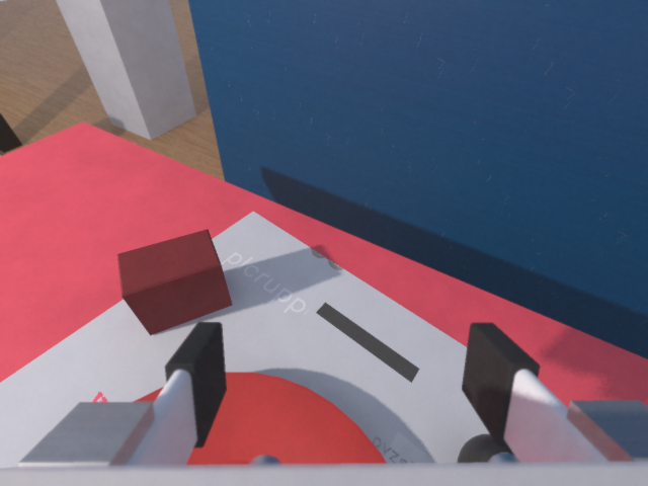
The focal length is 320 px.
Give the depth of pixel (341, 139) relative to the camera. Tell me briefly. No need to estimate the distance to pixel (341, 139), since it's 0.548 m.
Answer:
The depth is 0.548 m.
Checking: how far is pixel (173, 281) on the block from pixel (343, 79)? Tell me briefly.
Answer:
0.403 m
